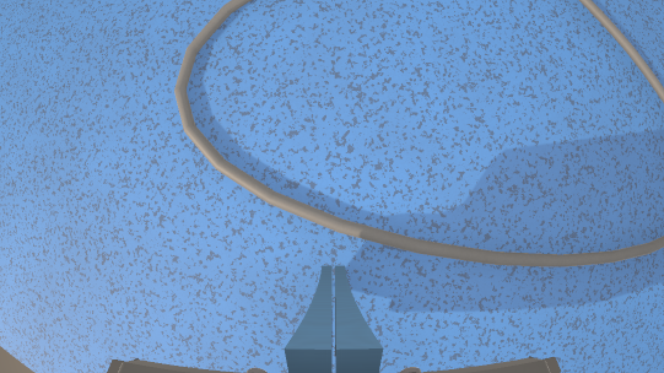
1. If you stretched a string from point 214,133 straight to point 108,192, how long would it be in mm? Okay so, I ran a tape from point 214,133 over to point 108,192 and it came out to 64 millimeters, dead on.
64 millimeters
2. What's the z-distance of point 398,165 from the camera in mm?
around 150 millimeters
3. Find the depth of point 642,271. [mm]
around 139 millimeters
